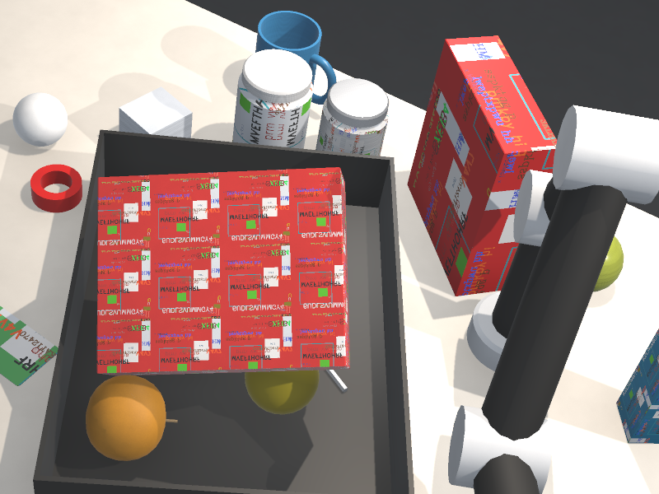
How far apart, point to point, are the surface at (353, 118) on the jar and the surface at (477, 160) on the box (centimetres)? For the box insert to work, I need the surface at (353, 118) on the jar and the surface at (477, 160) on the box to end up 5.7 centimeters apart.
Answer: 16.5 centimeters
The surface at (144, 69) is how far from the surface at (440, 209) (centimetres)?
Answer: 40.2 centimeters
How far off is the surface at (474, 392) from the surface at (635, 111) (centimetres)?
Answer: 166.4 centimeters
